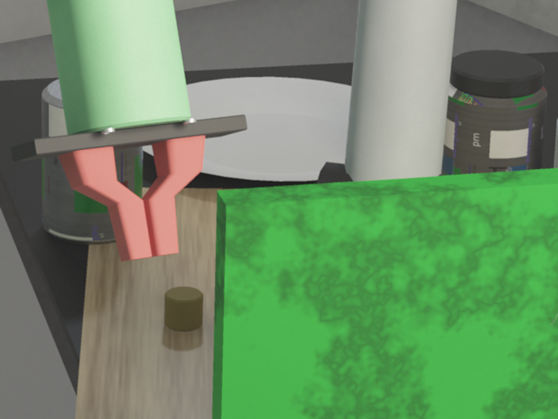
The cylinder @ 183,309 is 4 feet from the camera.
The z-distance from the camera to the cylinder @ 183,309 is 4 feet.
